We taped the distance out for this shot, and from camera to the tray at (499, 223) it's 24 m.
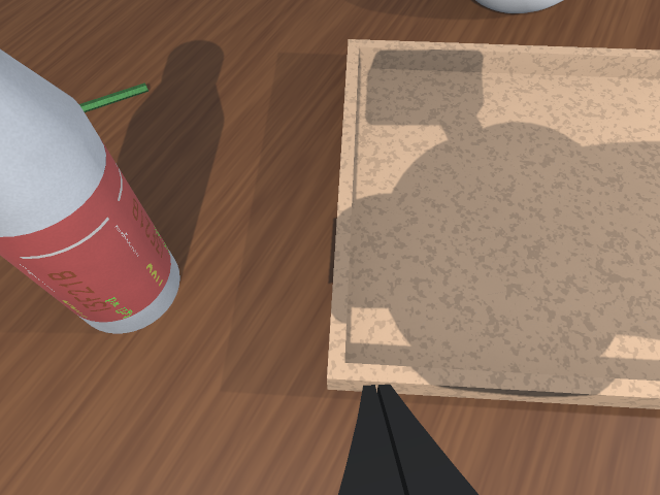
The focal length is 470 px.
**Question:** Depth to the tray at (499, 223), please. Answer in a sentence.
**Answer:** 24 m can't be right. It looks like about 24.2 centimeters.

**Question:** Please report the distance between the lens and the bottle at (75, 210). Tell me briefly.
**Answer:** Roughly 14.6 centimeters.

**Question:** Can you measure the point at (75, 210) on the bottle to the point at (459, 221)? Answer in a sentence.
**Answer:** My estimate is 17.5 centimeters.

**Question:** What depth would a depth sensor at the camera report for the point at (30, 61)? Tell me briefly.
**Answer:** Depth: 30.9 centimeters.

